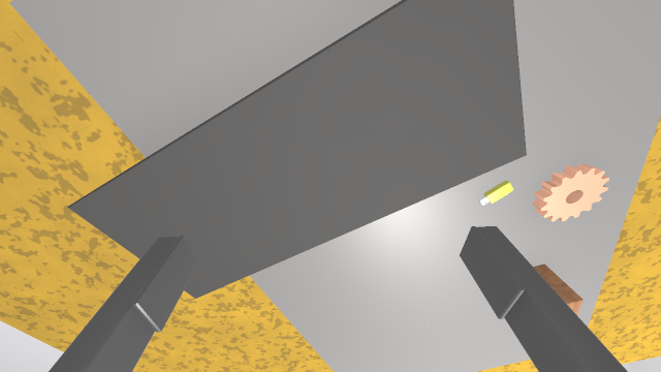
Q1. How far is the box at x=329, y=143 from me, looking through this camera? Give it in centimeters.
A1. 12.3 centimeters.

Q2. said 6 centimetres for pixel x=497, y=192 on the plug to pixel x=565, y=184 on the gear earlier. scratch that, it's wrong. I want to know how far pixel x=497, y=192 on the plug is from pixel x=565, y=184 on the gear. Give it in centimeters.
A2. 5.8 centimeters.

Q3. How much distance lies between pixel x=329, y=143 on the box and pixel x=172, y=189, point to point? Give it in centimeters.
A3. 9.3 centimeters.

